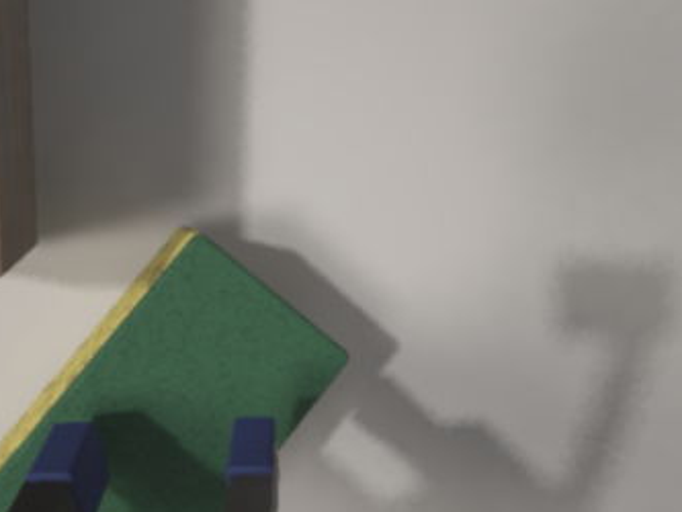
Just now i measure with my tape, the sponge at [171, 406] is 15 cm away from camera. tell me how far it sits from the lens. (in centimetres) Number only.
15
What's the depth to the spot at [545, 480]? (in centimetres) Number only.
26.6
